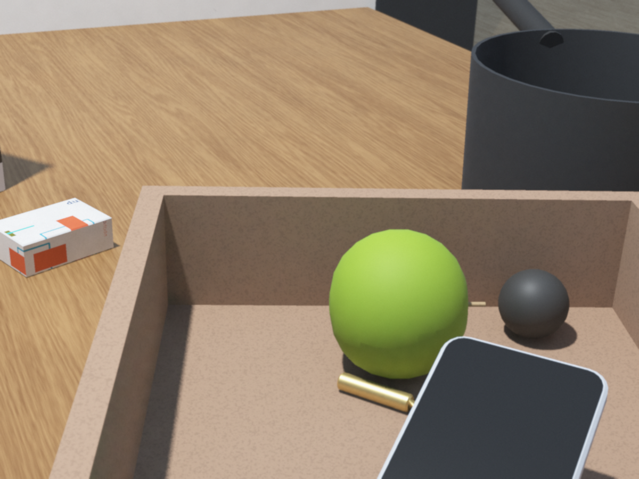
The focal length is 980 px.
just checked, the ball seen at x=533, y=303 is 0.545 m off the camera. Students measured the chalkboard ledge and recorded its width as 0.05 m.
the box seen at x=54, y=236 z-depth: 0.627 m.
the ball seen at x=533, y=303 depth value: 0.545 m.
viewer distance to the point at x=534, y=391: 0.422 m.
